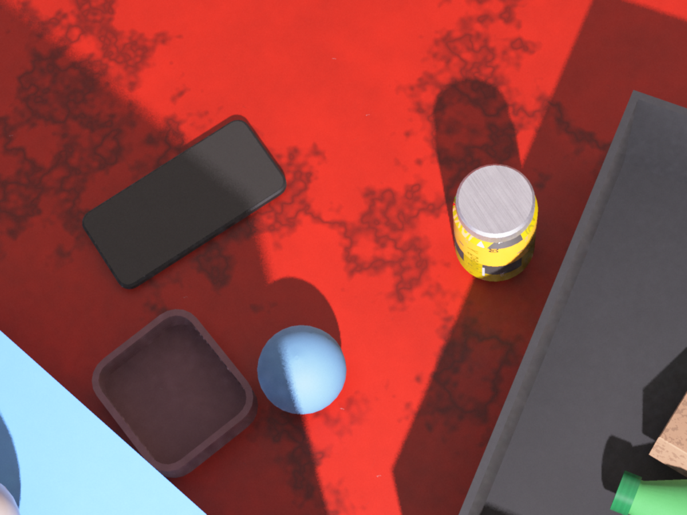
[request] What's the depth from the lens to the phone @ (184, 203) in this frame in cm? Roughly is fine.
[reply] 121 centimeters.
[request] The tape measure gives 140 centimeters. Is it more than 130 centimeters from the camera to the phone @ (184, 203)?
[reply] Yes.
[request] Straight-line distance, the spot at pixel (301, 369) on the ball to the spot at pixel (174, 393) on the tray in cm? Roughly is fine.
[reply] 14 centimeters.
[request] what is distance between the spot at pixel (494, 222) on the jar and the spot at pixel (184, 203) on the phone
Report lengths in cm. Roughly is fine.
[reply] 31 centimeters.
